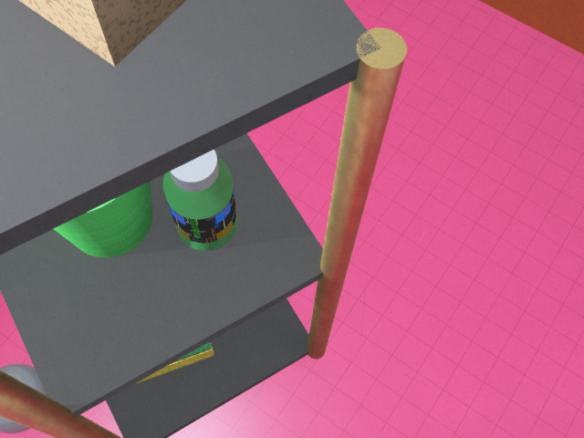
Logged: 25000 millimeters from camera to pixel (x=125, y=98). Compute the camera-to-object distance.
About 254 millimeters, going by the photo. Is 25000 millimeters a typo?
